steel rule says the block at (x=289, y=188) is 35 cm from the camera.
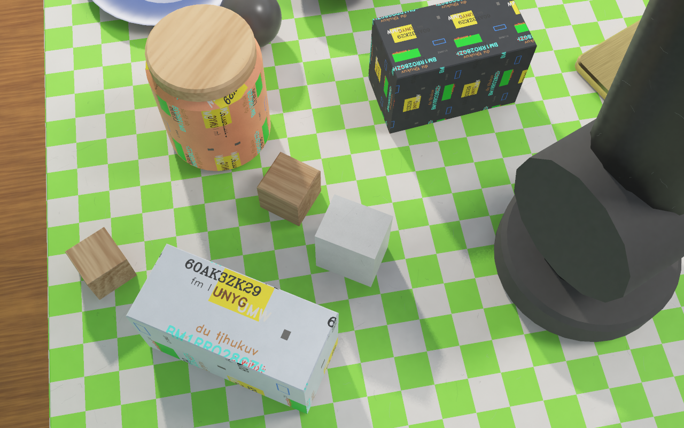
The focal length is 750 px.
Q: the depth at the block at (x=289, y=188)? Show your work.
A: Distance from the camera = 35.0 cm (as stated)
There's nothing to calculate: the depth is 35.0 cm.
